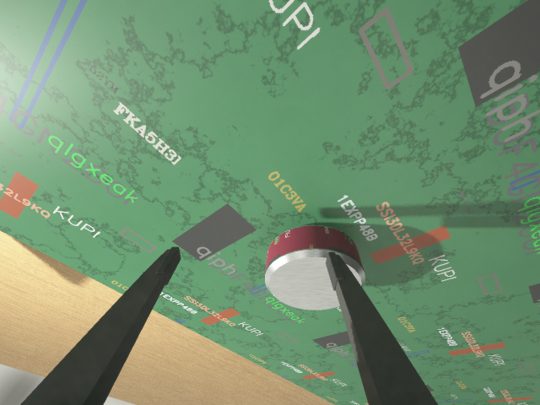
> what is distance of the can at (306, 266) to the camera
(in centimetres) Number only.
17.7
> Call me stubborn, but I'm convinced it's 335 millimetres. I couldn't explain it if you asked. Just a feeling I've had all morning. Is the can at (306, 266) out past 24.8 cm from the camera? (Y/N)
N.
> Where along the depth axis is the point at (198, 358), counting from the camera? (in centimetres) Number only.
210.3
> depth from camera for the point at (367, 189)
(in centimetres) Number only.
17.2
